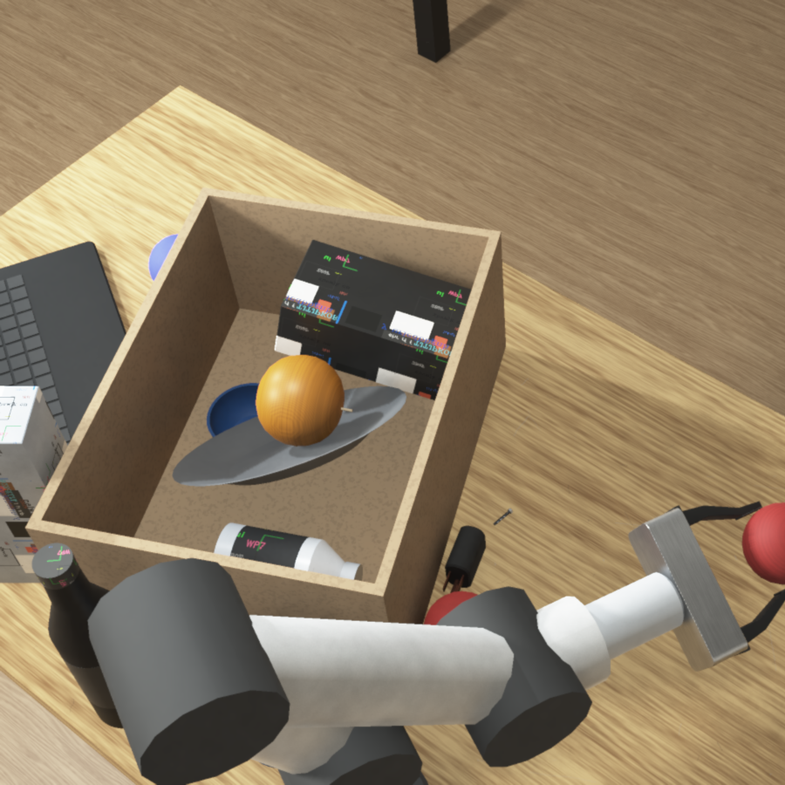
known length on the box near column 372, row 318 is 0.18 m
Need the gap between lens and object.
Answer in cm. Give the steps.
Actual span = 18.0 cm, as given
Opposite edges: (287, 293), (453, 345)
Apparent span = √((453 − 287)² + (345 − 293)²) = 174 px
Focal length ≈ 1360 px
Depth = focal length × actual span ÷ apparent span = 1360 × 18.0 ÷ 174 = 140.7 cm
